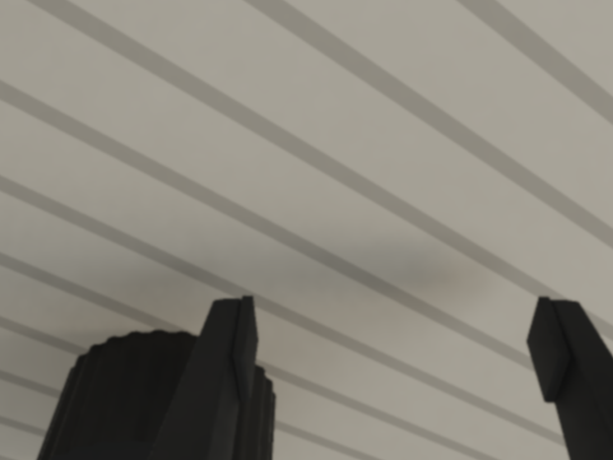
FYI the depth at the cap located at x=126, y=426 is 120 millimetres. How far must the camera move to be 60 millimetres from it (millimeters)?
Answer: That comes to 60 millimetres.
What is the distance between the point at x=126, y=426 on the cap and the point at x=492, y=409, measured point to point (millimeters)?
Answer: 89 millimetres
